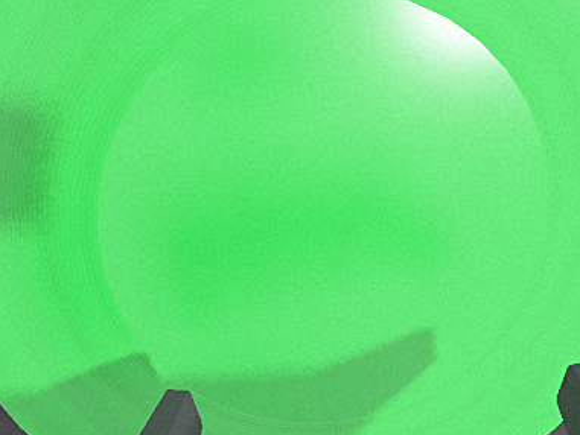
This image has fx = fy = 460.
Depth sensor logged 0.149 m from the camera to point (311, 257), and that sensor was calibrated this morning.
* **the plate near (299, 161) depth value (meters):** 0.138
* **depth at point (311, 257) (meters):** 0.149
